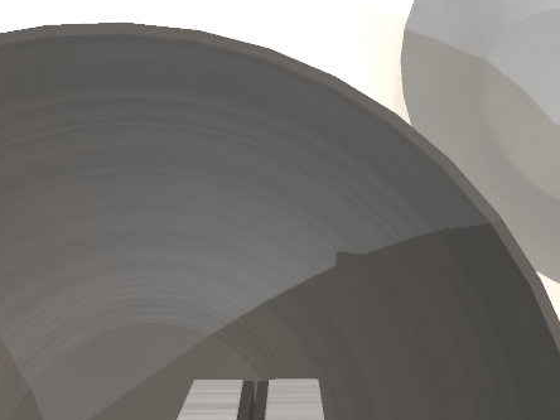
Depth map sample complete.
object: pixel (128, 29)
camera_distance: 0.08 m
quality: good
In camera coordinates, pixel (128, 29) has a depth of 0.08 m.
